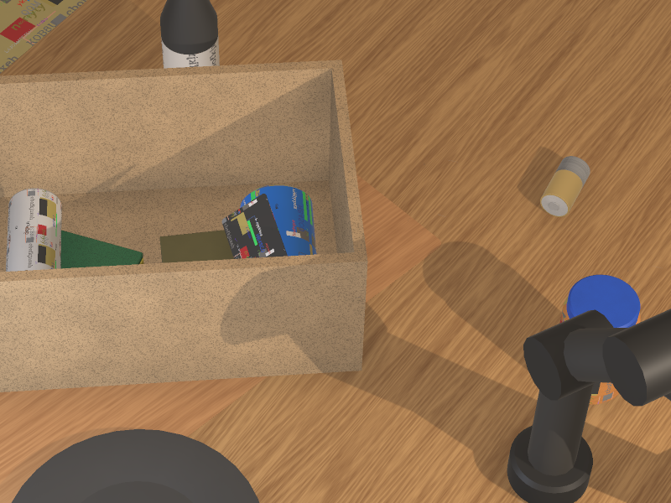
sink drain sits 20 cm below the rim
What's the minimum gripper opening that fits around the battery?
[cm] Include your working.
Depth: about 182.8 cm
Edge pixels: (552, 179), (578, 194)
Apparent size = sqrt((578 - 552)^2 + (194 - 179)^2) = 30 px
Focal length: about 1740 px
Actual size = depth * apparent size / focal length = 182.8 * 30 / 1740 = 3.2 cm
